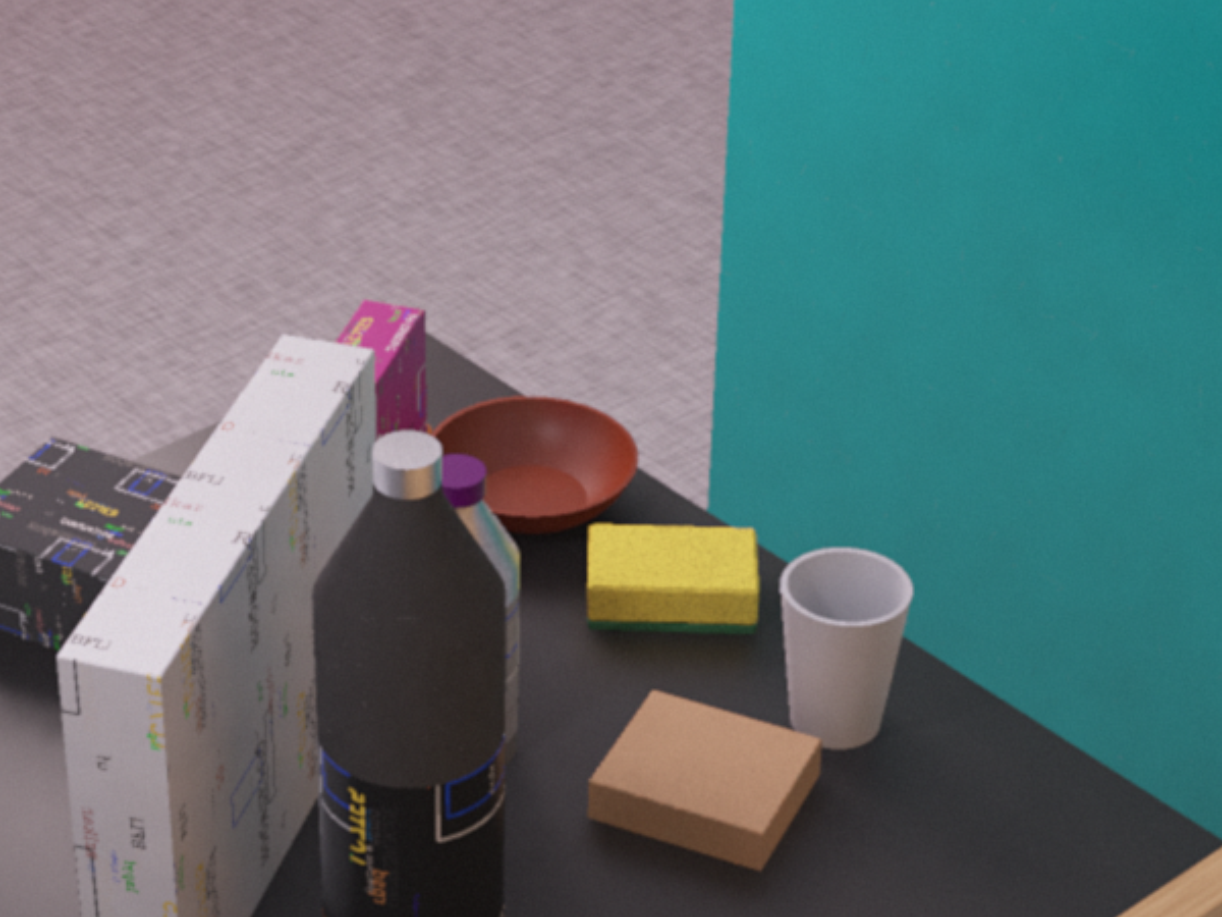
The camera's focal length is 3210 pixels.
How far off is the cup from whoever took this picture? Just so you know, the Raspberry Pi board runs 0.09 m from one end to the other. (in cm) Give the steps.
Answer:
Physical span ≈ 10.2 cm
Edge pixels: (811, 735), (855, 551)
Span in pixels = √((855 − 811)² + (735 − 551)²) = 189 px
Distance from the camera = focal length × physical span ÷ span in pixels = 3210 × 10.2 ÷ 189 = 173.2 cm
